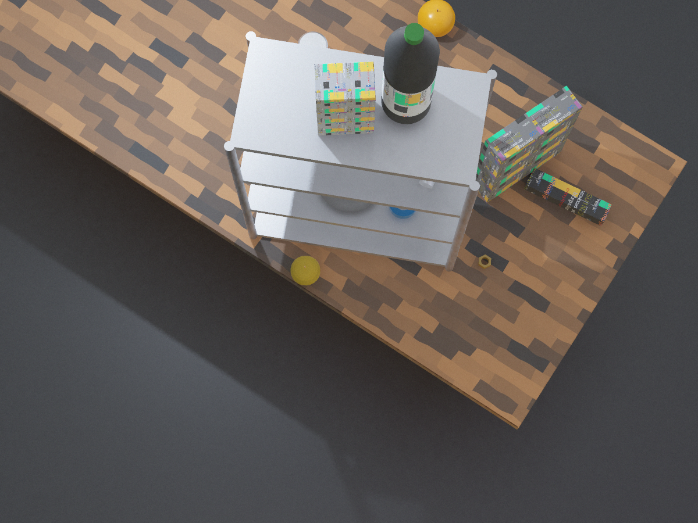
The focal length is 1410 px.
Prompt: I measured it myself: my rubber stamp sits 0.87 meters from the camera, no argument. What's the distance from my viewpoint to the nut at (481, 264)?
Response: About 3.03 meters.

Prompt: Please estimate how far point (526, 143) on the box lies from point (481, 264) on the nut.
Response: Estimated: 0.35 meters.

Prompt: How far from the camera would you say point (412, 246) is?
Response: Somewhere near 3.04 meters.

